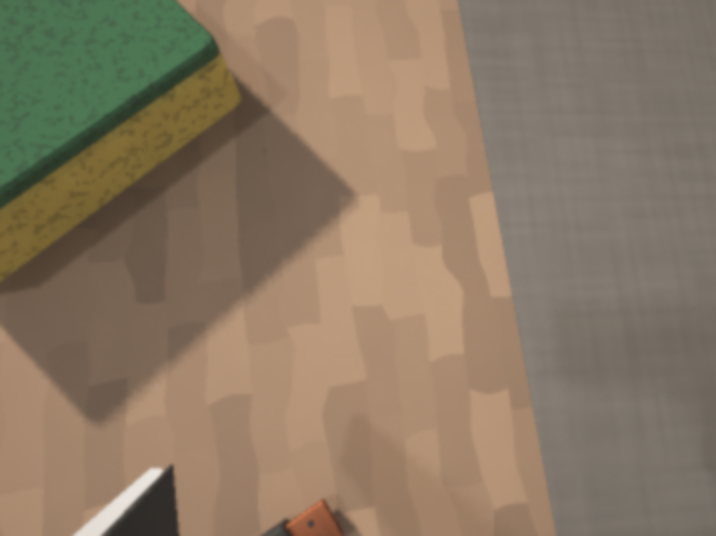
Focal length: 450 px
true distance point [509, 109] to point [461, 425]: 12 cm
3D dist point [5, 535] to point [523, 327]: 16.6 cm
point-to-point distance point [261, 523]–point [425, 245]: 10.2 cm
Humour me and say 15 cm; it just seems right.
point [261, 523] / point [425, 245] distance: 10.2 cm
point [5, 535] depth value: 14.2 cm
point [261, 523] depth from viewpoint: 13.8 cm
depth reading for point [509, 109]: 17.1 cm
